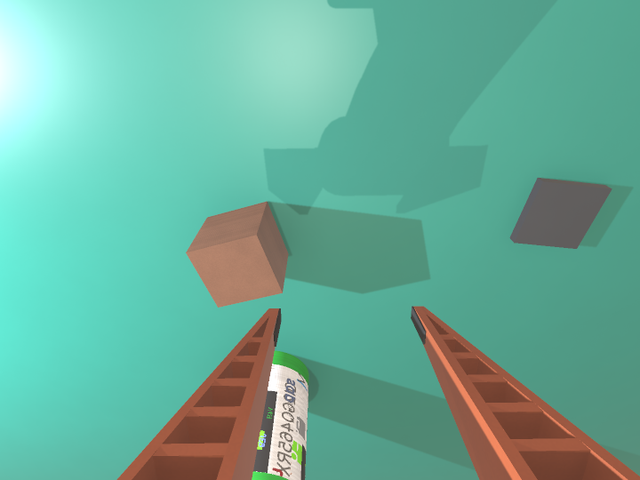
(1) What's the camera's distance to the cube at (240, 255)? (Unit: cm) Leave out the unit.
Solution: 20.7
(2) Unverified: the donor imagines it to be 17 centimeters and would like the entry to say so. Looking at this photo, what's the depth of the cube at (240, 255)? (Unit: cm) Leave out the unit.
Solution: 20.7
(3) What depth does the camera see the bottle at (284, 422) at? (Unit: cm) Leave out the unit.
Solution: 26.3
